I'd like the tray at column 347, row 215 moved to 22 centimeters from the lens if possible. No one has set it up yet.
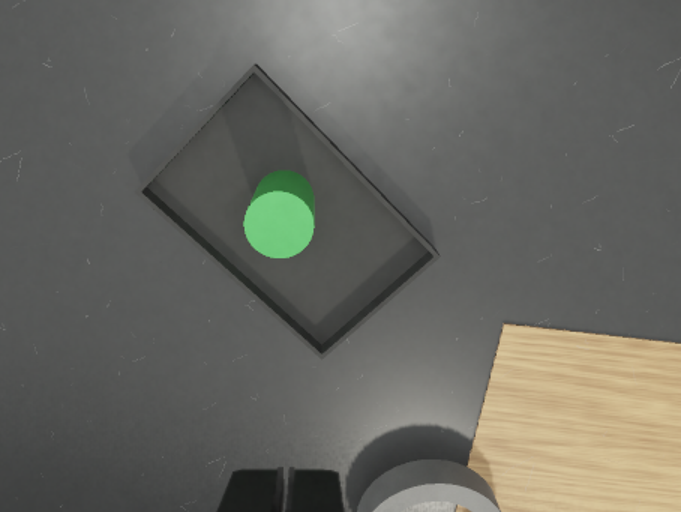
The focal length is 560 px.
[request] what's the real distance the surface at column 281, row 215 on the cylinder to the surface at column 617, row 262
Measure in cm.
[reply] approx. 22.3 centimeters
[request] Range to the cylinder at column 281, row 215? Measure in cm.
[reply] approx. 28.2 centimeters
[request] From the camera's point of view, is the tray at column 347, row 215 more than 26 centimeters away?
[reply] yes
